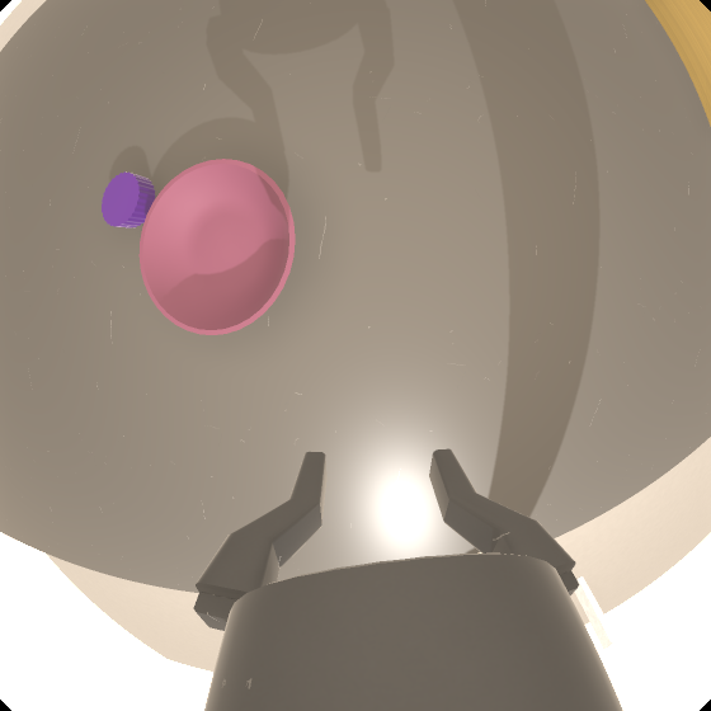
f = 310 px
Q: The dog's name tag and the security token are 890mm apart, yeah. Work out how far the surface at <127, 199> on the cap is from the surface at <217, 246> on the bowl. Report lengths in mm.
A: roughly 78mm
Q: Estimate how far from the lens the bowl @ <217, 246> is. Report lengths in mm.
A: Estimated at 172mm.
